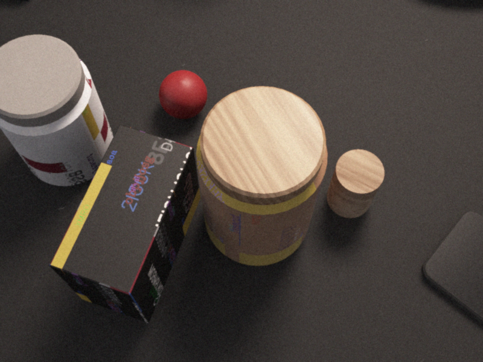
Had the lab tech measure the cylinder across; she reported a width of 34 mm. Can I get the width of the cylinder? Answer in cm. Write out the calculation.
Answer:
Physical size = 3.4 cm (from the question)
There's nothing to calculate: the width is 3.4 cm.
